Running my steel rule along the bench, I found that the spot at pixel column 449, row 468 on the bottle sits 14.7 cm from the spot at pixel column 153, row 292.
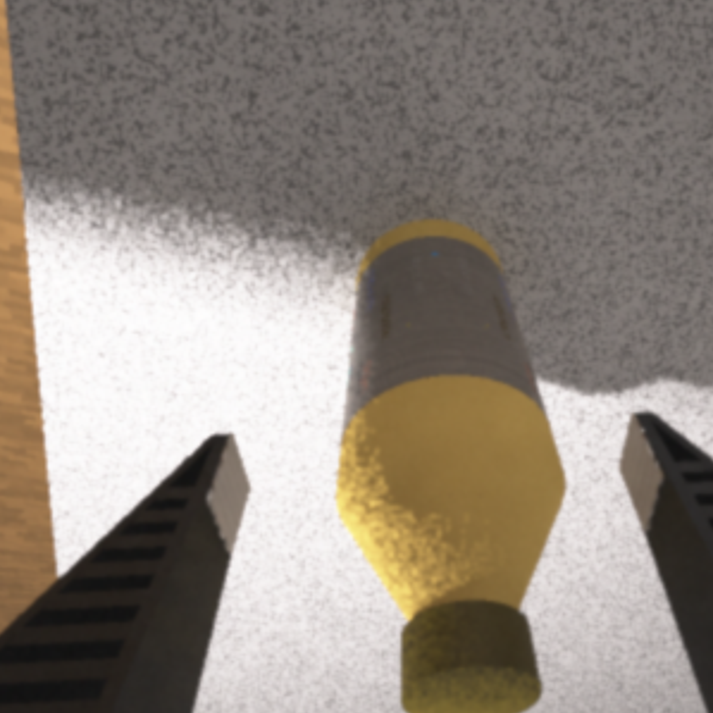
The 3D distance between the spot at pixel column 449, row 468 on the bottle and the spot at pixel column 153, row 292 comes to 14.7 cm.
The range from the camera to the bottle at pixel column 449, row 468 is 11.6 cm.
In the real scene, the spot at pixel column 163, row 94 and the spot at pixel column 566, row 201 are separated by 13.4 cm, point to point.
